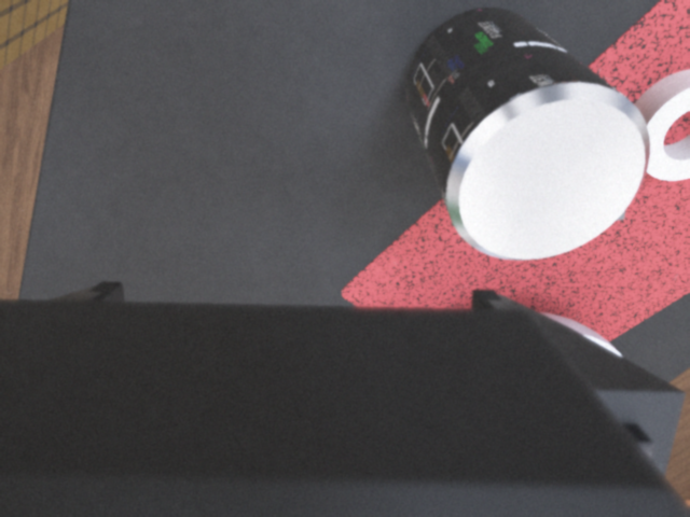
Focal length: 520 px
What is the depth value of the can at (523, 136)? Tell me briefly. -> 174 millimetres.
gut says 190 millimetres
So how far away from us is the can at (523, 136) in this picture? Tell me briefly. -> It's about 174 millimetres away.
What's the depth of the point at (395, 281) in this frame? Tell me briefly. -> It's 357 millimetres away.
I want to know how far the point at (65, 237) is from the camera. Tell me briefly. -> That's 321 millimetres.
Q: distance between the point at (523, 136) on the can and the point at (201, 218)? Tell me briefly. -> Estimated: 207 millimetres.
